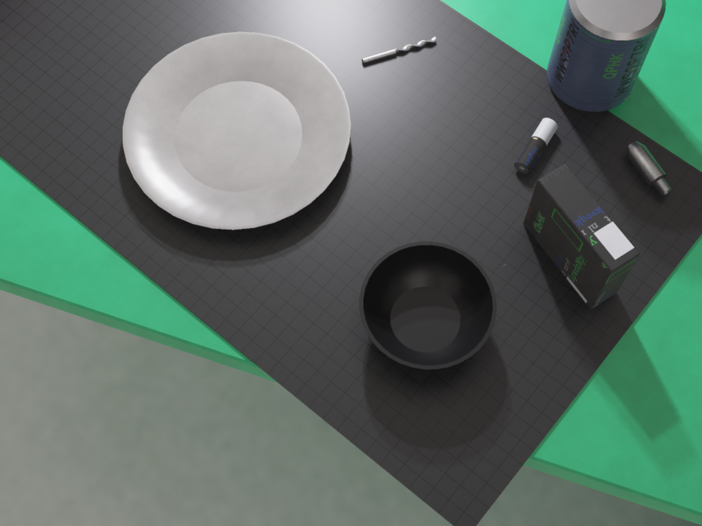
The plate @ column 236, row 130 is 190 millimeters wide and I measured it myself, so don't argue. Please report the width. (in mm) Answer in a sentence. Measured across, the plate @ column 236, row 130 comes to 190 millimeters.
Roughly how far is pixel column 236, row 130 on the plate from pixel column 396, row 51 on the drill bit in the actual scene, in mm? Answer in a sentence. The 3D distance between pixel column 236, row 130 on the plate and pixel column 396, row 51 on the drill bit comes to 159 millimeters.
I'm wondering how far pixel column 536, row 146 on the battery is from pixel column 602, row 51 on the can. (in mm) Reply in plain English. Straight-line distance, pixel column 602, row 51 on the can to pixel column 536, row 146 on the battery: 97 millimeters.
